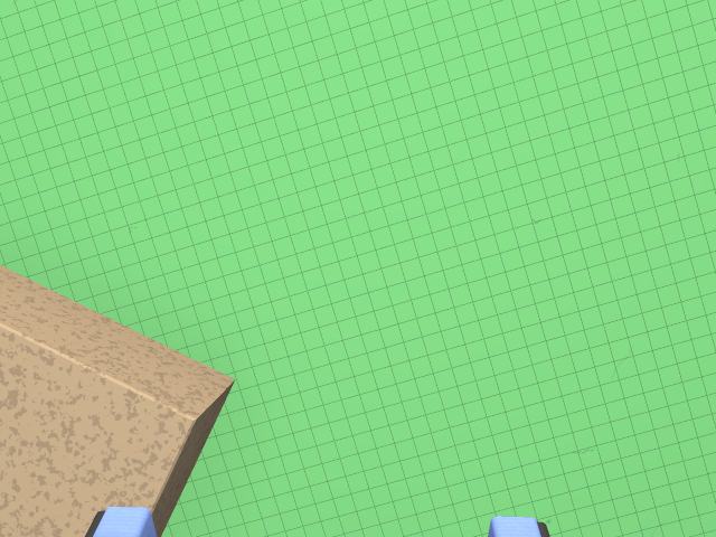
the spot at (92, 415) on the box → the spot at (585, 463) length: 8 inches.
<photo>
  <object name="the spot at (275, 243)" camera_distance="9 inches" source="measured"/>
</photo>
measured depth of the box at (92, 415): 7 inches.
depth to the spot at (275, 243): 9 inches.
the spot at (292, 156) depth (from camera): 9 inches.
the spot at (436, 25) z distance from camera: 9 inches.
